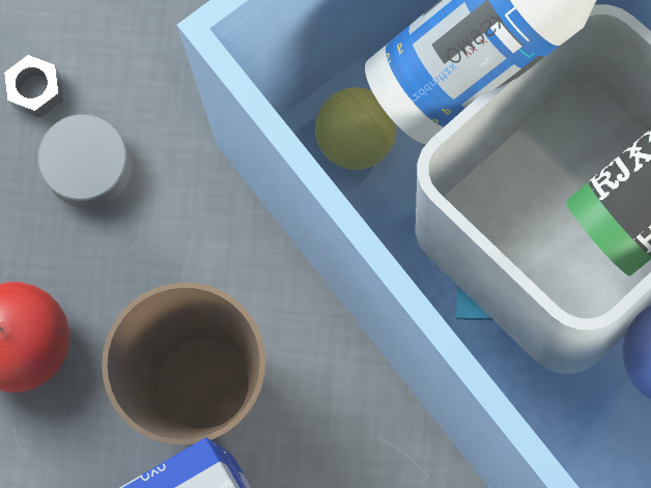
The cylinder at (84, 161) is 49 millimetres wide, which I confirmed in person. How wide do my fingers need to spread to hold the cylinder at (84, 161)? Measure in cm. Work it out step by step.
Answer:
Actual size = 4.9 cm, as given
So the width is 4.9 cm.
